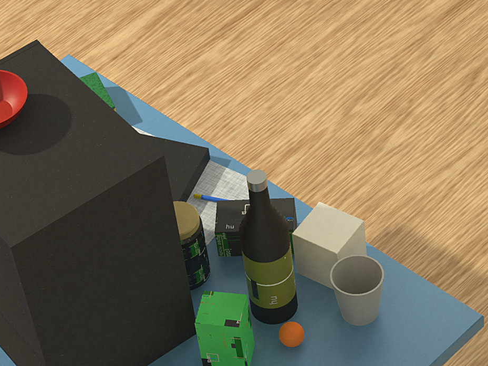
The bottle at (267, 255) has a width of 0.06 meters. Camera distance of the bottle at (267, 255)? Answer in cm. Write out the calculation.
True span: about 6.0 cm (from the question)
Opposite edges: (241, 250), (290, 243)
Apparent span = sqrt((290 - 241)^2 + (250 - 243)^2) = 49 px
Focal length: about 1640 px
Depth = focal length * true span / apparent span = 1640 * 6.0 / 49 = 200.8 cm
